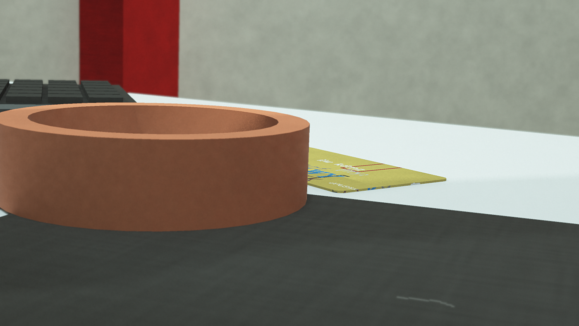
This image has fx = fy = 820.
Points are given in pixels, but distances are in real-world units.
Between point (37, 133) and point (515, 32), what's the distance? 2296 mm
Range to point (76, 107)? 277 mm
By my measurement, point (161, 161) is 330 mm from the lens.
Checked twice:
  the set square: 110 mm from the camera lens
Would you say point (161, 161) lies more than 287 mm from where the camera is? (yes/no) yes
